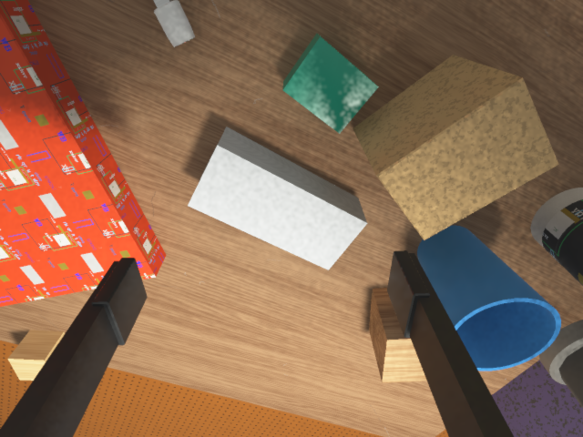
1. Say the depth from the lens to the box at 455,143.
The box at 455,143 sits about 6.4 inches away.
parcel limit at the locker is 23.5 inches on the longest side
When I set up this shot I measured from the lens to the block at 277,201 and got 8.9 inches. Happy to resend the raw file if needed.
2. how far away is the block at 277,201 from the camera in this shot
It's 8.9 inches away.
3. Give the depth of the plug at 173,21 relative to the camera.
7.6 inches.
